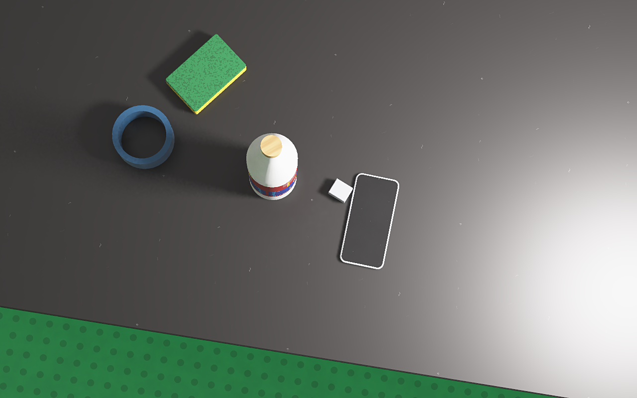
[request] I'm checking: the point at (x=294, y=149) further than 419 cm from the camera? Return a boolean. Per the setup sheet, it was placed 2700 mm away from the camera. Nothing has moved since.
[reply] False
